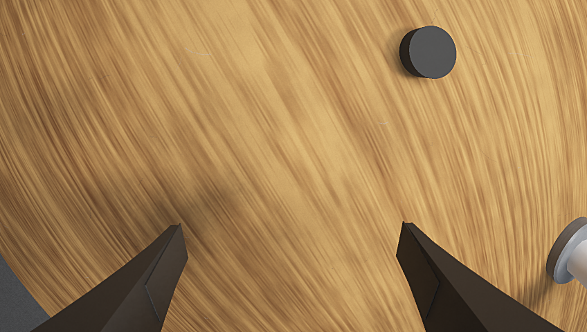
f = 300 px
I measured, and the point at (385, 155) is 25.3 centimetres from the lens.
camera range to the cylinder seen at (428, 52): 20.3 centimetres.
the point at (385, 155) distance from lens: 25.3 centimetres.
